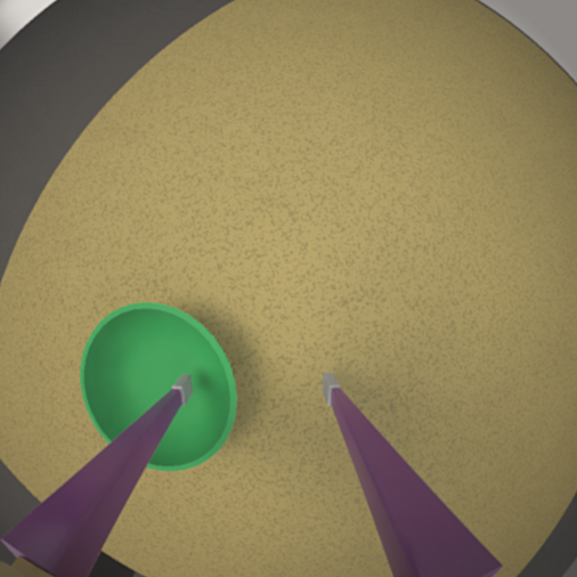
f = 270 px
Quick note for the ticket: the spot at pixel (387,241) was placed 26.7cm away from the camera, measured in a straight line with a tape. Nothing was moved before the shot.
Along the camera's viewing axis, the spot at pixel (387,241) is 26.7cm out.
